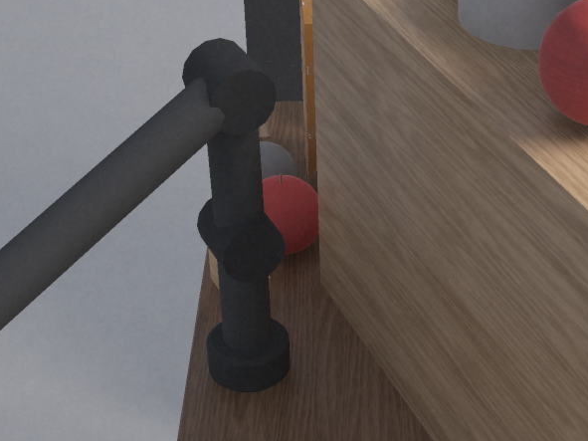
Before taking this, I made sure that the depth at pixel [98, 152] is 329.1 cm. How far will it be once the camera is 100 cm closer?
229.1 cm
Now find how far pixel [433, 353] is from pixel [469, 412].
Around 6 cm
